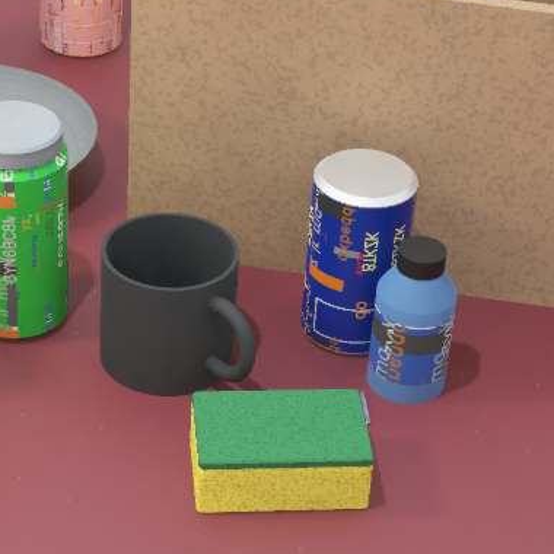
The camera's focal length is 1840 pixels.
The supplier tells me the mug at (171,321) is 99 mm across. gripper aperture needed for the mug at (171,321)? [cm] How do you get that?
True size ≈ 9.9 cm (your figure)
Answer: 9.9 cm
